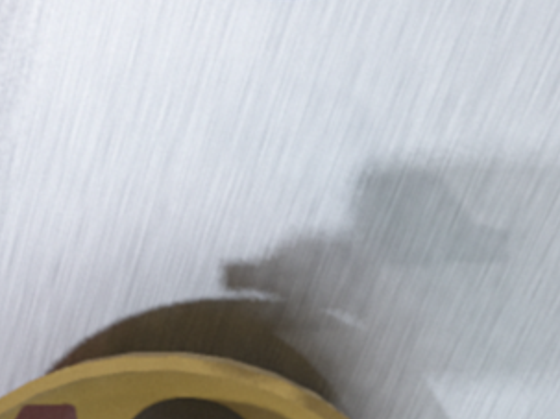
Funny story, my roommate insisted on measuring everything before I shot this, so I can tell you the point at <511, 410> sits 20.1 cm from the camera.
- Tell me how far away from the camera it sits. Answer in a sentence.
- The z-distance from the camera to the point at <511, 410> is 20.1 cm.
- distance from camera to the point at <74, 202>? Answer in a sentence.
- The range from the camera to the point at <74, 202> is 18.9 cm.
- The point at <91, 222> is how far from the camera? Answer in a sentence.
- Relative to the camera, the point at <91, 222> sits at a depth of 19 cm.
